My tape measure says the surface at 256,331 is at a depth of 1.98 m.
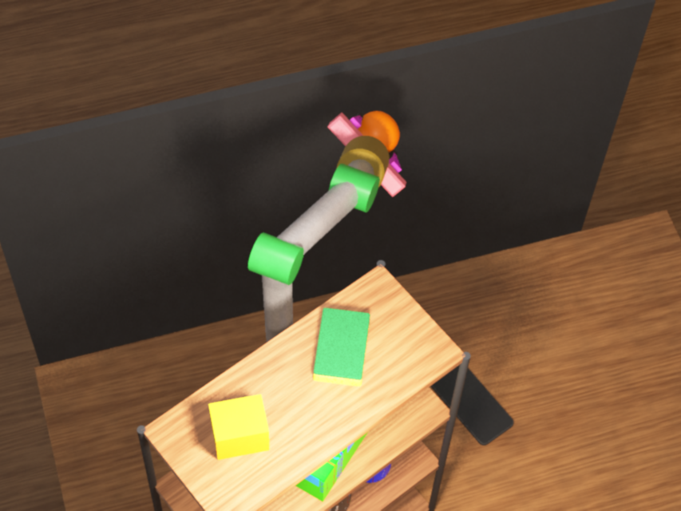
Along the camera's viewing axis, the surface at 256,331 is 1.98 m out.
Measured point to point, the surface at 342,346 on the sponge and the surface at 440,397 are 0.49 m apart.
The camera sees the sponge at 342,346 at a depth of 1.47 m.
